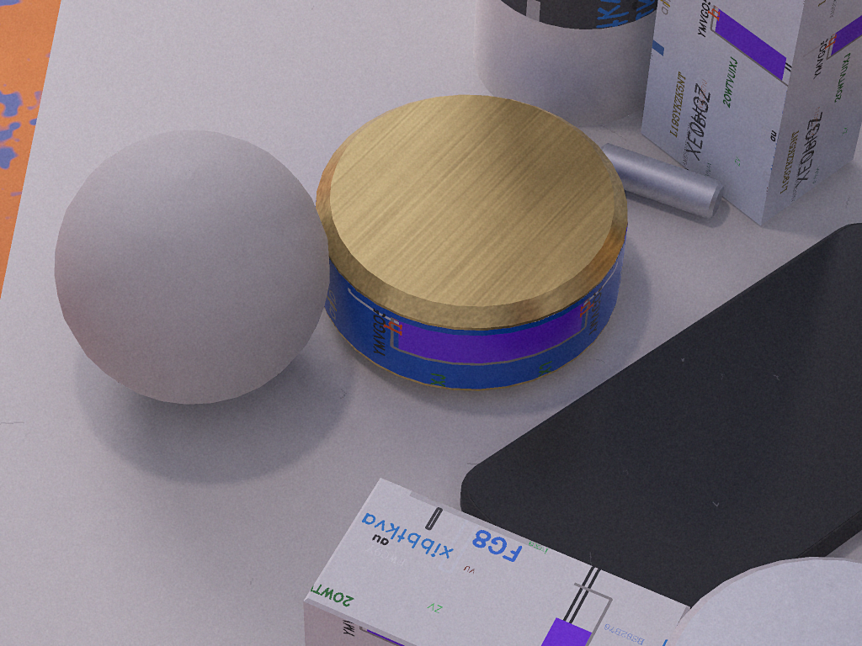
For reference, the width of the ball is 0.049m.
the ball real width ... 0.049m
